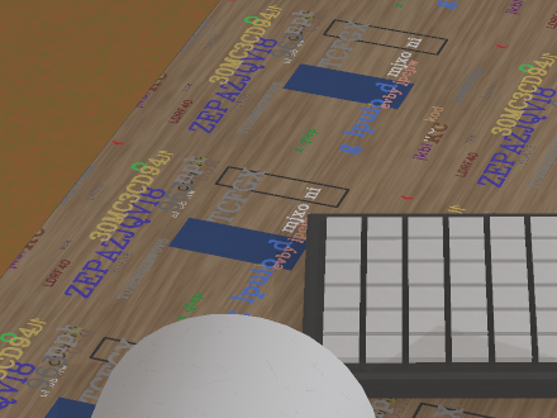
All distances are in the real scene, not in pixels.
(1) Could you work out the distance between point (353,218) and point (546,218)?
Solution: 9 cm
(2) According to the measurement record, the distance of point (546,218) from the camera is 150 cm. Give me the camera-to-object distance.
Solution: 150 cm
